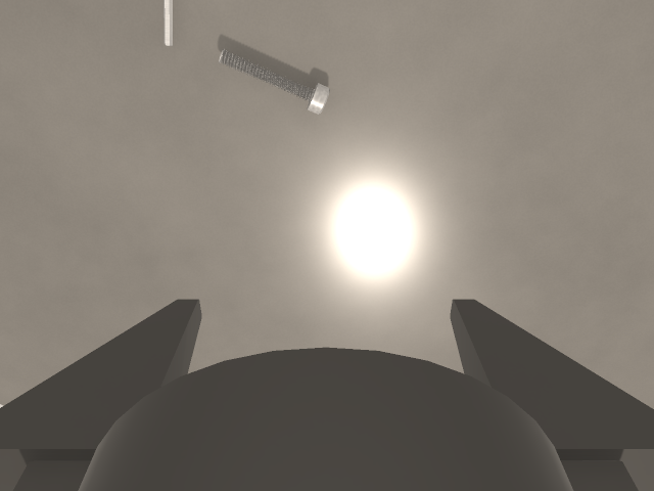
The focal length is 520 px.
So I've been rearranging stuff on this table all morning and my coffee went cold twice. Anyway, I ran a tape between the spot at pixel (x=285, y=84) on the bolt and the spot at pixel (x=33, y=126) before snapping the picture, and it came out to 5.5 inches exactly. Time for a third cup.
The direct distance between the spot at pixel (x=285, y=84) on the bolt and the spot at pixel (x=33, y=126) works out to 5.5 inches.
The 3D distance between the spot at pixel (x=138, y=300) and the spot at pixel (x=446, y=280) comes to 7.8 inches.
